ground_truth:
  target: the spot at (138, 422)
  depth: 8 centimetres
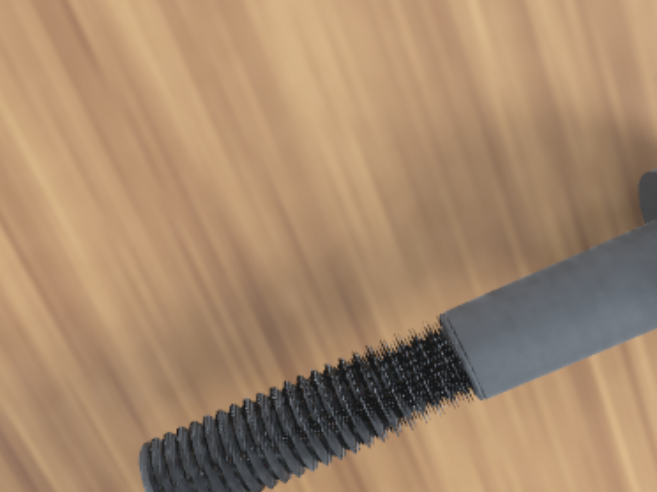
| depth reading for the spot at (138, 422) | 8 centimetres. |
